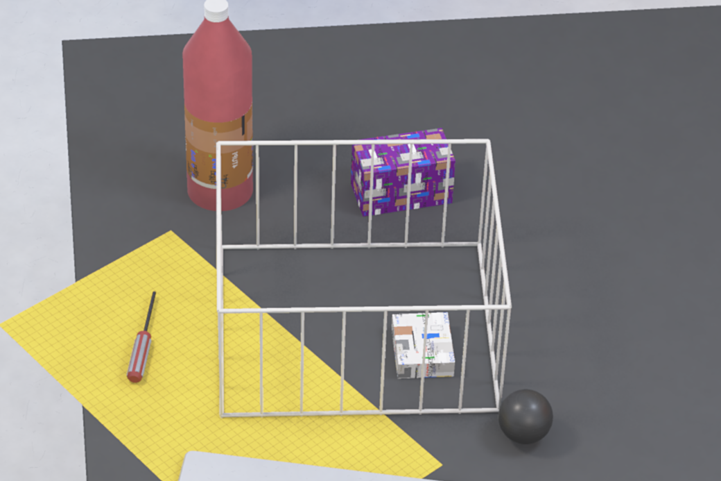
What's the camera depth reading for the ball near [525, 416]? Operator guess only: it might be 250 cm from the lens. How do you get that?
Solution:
True size ≈ 6.5 cm
Opposite edges: (498, 416), (552, 416)
Size in pixels = 552 - 498 = 54 px
Focal length ≈ 2330 px
Distance = focal length · true size / size in pixels = 2330 · 6.5 / 54 = 280.5 cm
